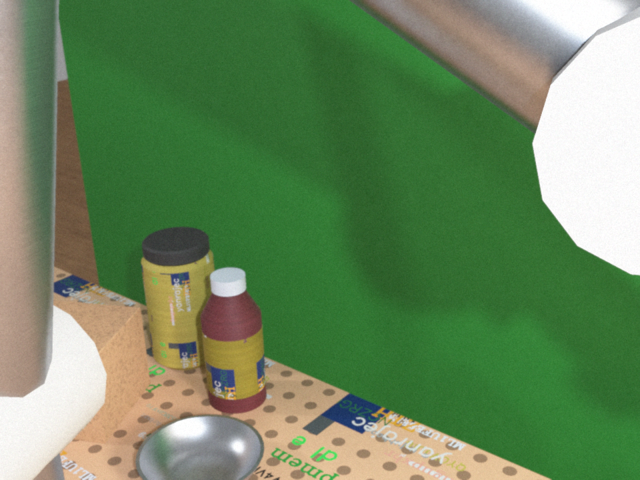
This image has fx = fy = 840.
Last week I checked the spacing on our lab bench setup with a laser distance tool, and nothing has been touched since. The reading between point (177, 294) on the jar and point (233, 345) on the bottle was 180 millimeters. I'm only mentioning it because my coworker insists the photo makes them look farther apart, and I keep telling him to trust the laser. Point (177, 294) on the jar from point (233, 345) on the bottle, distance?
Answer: 180 millimeters
